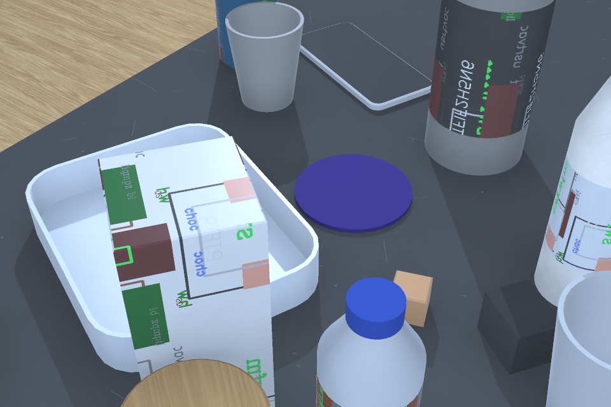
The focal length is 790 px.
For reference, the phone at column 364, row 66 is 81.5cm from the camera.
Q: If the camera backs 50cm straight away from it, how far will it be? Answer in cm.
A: That would be 131.5cm.
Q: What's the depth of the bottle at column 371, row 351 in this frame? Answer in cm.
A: The depth is 39.3cm.
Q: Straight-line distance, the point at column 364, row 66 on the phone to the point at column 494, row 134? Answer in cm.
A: Straight line: 20cm.
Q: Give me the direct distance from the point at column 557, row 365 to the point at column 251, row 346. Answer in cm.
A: It comes to 17.6cm.
